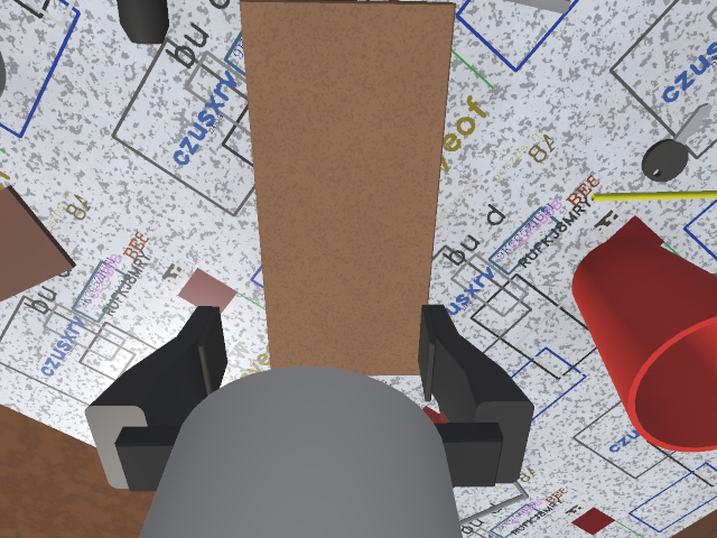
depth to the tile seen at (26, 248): 27.8 cm
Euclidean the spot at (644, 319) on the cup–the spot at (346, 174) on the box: 14.6 cm
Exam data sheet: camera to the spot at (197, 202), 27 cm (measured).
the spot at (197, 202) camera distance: 27 cm
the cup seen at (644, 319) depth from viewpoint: 22.1 cm
